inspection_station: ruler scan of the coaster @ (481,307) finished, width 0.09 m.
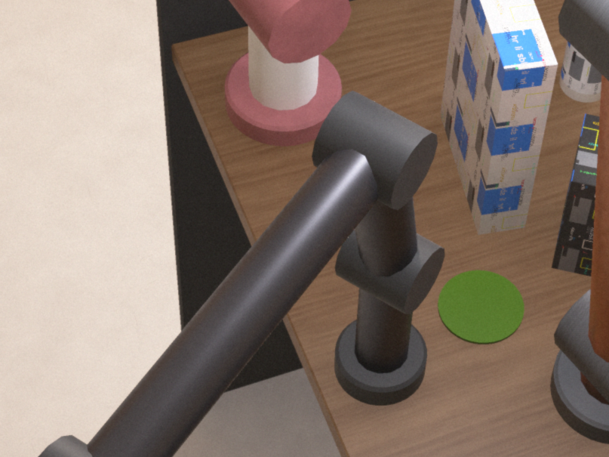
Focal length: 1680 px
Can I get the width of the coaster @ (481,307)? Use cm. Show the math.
True size = 9.0 cm (given)
There's nothing to calculate: the width is 9.0 cm.
